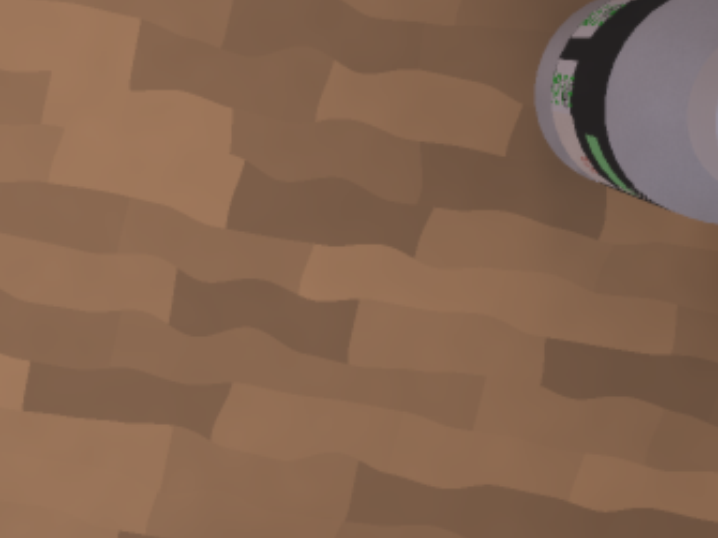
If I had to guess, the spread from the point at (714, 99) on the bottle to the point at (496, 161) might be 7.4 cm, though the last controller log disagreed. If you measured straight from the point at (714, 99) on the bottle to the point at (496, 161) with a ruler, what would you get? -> About 9.2 cm
